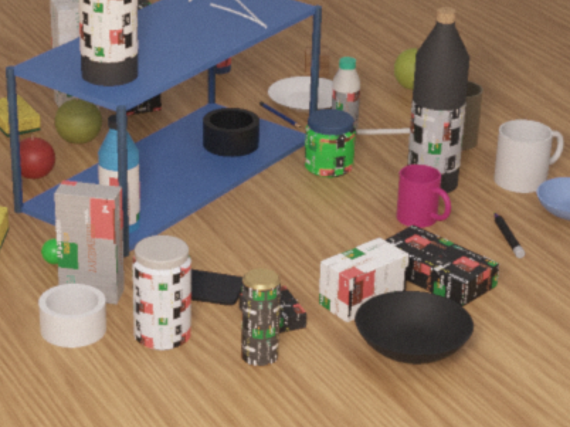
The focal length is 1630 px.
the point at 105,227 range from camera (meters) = 2.34
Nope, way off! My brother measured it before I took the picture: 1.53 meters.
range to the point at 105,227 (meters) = 1.53
